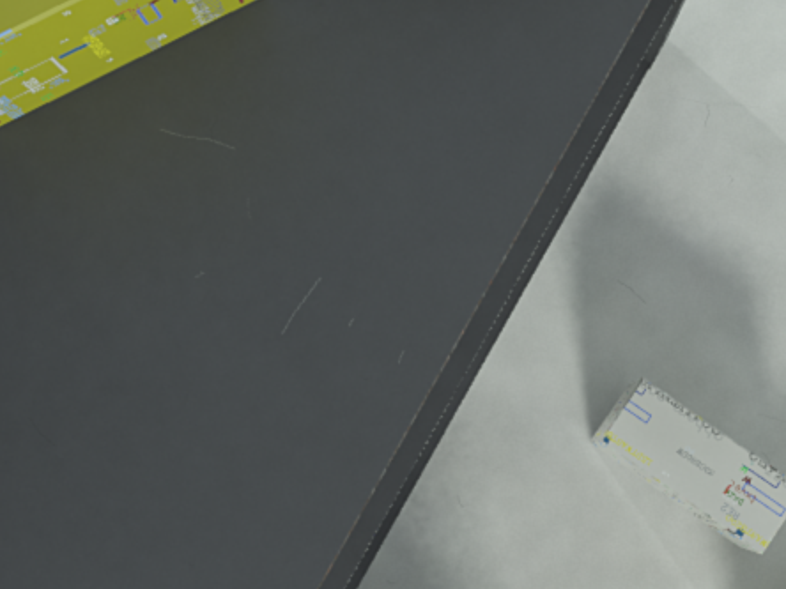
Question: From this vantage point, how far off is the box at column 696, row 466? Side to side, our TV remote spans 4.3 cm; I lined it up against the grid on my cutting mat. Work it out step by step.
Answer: Real size ≈ 3.2 cm
Opposite edges: (674, 499), (720, 432)
Size in pixels = sqrt((720 - 674)^2 + (499 - 432)^2) = 81 px
Focal length ≈ 2540 px
Depth = focal length * real size / size in pixels = 2540 * 3.2 / 81 = 100.3 cm
